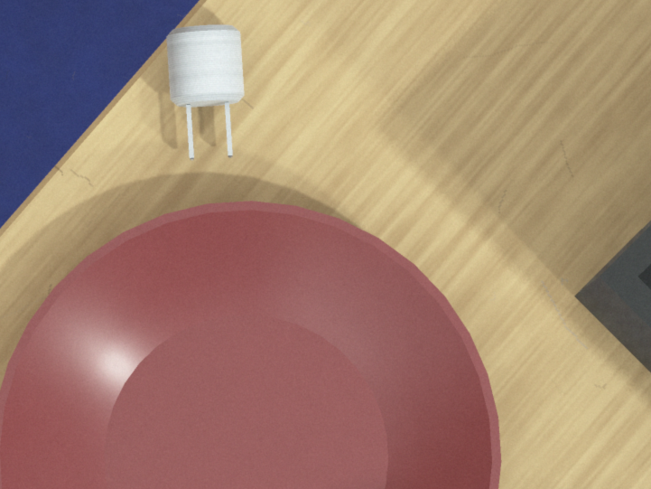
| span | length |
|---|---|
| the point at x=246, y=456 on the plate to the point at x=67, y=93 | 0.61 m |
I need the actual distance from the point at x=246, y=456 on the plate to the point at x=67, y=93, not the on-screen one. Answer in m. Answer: You said it's 0.61 m.
